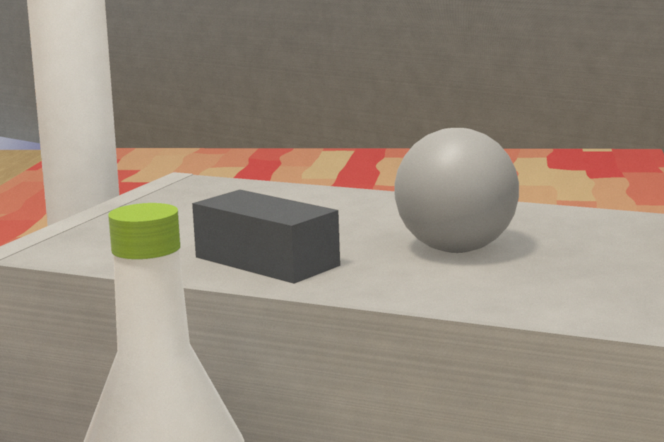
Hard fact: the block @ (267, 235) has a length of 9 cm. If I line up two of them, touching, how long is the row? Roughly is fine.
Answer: 18 cm
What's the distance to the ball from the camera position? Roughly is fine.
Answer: about 66 cm
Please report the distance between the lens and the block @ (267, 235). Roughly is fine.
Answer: about 66 cm
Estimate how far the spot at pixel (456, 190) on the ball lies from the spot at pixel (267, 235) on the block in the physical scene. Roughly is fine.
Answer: about 11 cm
